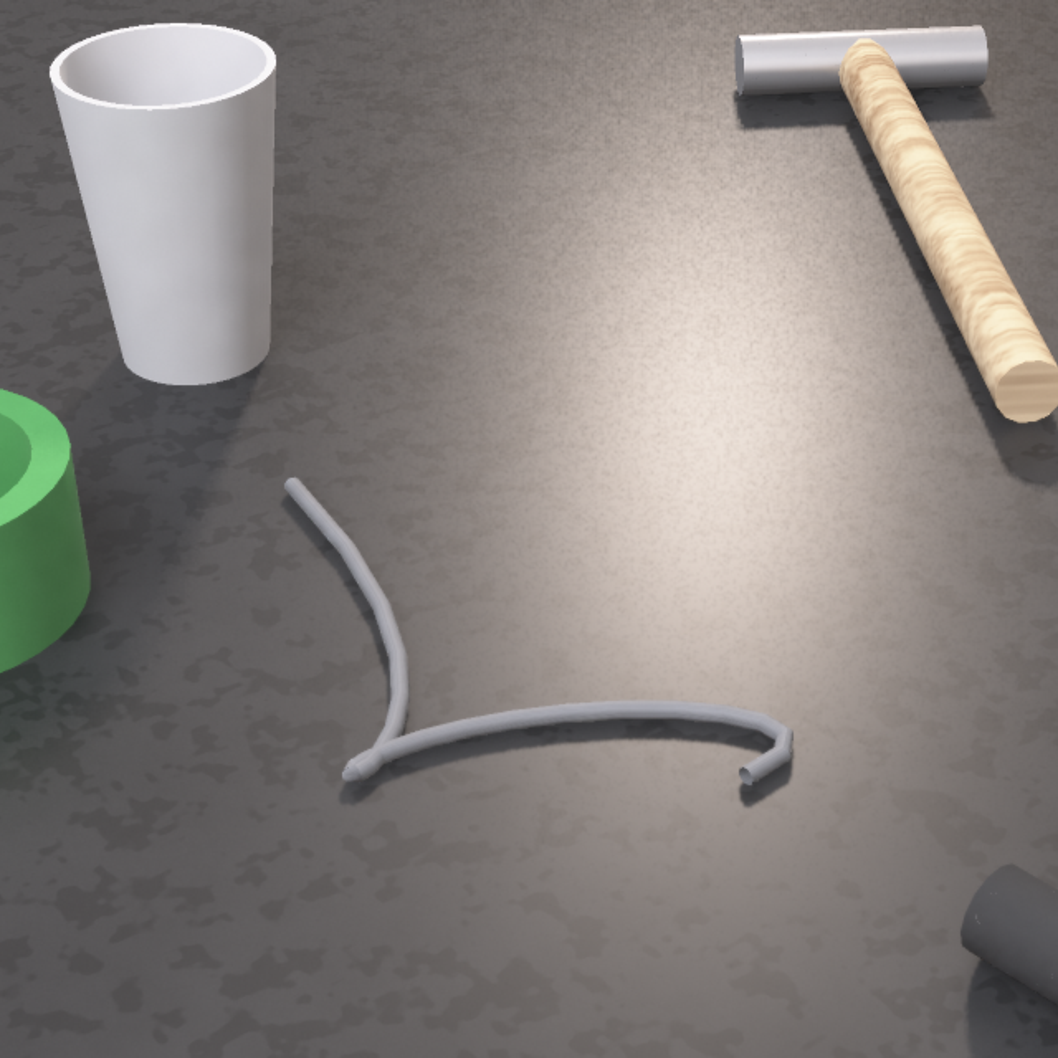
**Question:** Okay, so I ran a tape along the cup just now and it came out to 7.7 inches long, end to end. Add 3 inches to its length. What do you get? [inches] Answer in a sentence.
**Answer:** It works out to 10.7 inches.

